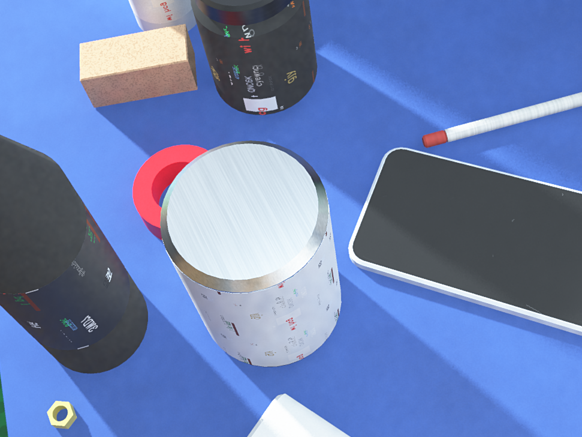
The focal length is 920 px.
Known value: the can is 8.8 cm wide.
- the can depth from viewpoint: 48.5 cm.
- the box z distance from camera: 68.1 cm.
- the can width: 8.8 cm.
